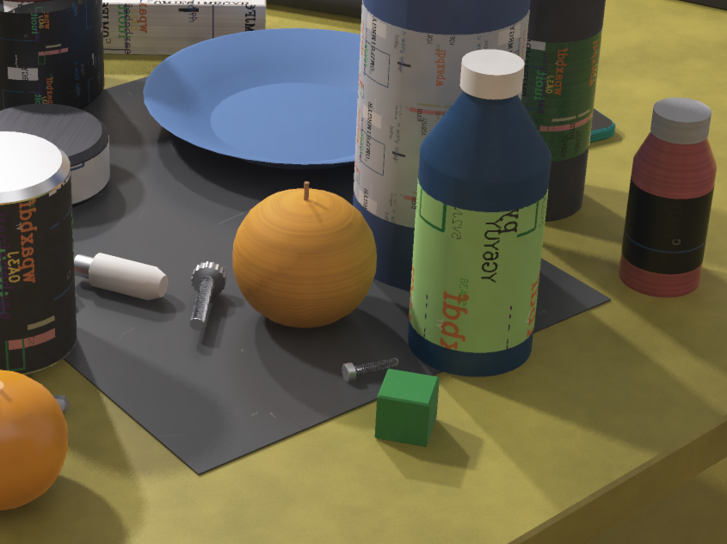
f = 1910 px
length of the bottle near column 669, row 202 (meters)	0.111
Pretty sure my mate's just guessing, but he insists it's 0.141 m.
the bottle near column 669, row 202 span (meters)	0.111
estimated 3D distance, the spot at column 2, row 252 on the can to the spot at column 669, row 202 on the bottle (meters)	0.36
